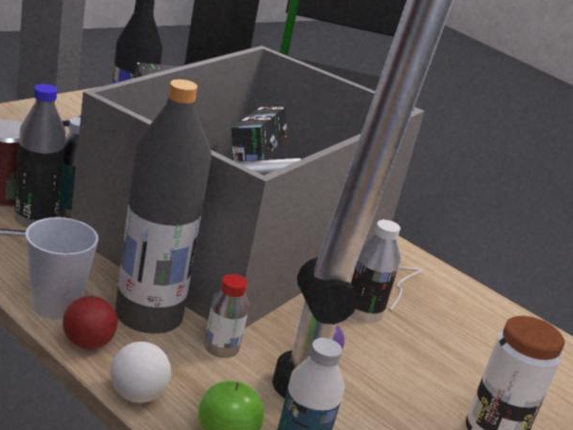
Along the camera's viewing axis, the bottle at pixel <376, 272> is 1191 mm out.
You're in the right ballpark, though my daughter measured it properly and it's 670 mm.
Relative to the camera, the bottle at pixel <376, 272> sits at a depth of 670 mm.
